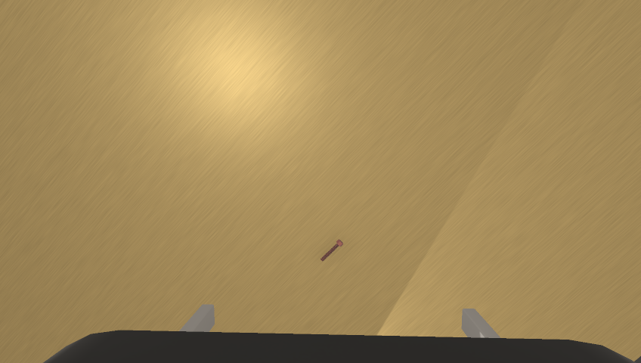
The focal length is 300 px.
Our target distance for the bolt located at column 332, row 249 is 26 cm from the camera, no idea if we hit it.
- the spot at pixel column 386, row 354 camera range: 6.5 cm
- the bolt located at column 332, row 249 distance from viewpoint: 23.4 cm
